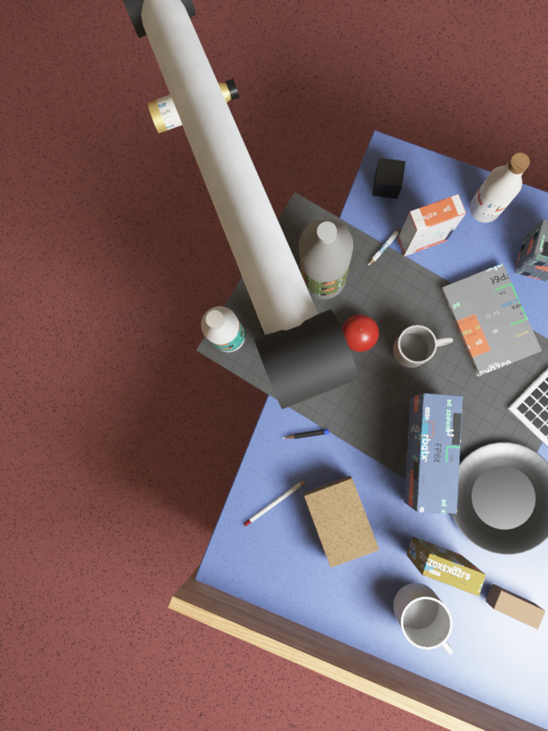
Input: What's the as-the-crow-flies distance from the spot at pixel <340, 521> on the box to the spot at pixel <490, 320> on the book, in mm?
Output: 469 mm
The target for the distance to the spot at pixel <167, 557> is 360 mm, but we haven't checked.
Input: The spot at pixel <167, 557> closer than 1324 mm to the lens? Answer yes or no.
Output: No
